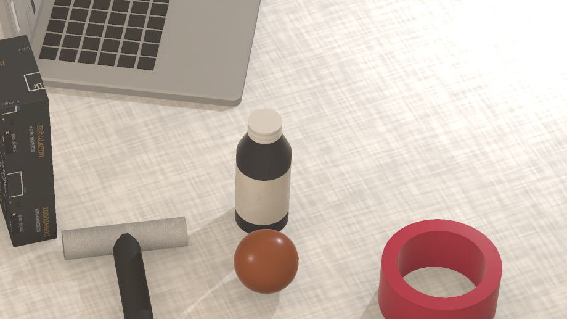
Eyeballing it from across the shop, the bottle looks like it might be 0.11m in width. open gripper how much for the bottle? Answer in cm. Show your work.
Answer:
Distance ≈ 199.7 cm
Endpoints: (235, 170), (290, 171)
Apparent size = √((290 - 235)² + (171 - 170)²) = 55 px
Focal length ≈ 2280 px
Physical size = distance × apparent size / focal length = 199.7 × 55 / 2280 = 4.8 cm
